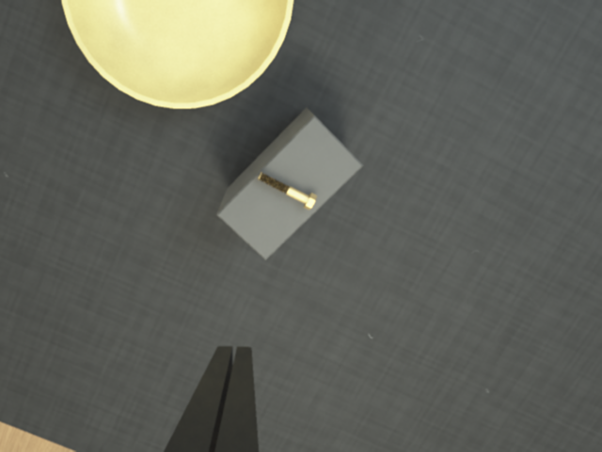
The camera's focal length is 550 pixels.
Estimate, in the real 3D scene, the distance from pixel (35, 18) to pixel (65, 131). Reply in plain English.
Around 7 centimetres, point to point.
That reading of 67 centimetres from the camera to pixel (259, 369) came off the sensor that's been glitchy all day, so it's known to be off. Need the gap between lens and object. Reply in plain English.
Around 40.8 centimetres.
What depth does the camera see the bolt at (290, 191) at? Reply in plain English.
It's roughly 29.1 centimetres from the lens.
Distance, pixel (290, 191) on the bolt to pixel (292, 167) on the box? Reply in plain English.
About 1.4 centimetres.
